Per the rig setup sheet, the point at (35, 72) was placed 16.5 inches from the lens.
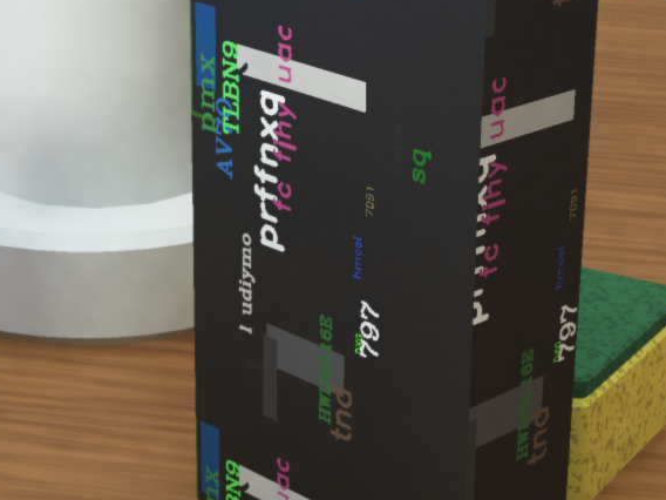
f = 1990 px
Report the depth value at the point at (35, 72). 16.5 inches
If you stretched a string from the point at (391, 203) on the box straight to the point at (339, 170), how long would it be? Approximately 0.5 inches
